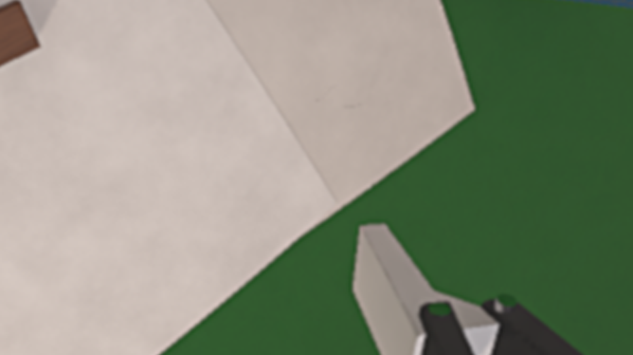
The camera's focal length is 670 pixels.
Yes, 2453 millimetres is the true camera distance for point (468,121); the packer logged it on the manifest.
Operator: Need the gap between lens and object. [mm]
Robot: 2453
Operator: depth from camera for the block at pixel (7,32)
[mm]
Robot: 486
